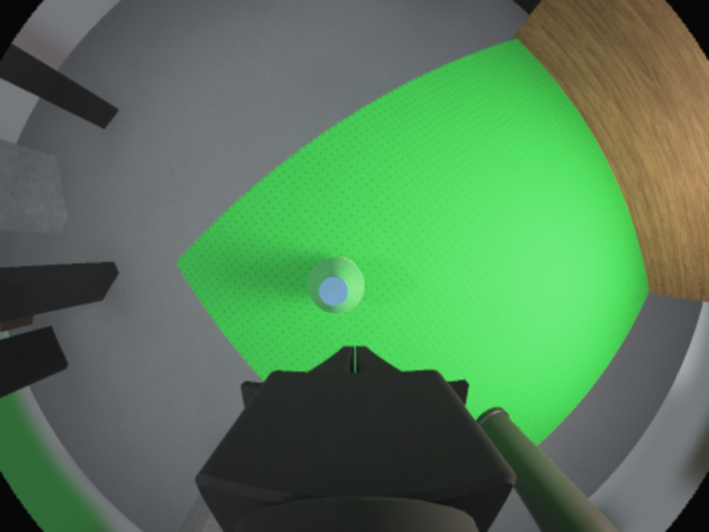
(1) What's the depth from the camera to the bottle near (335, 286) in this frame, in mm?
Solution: 259
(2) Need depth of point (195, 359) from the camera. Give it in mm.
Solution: 1046
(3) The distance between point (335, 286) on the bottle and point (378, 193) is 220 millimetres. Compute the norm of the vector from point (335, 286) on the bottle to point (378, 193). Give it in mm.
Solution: 220
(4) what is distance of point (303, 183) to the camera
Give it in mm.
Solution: 410
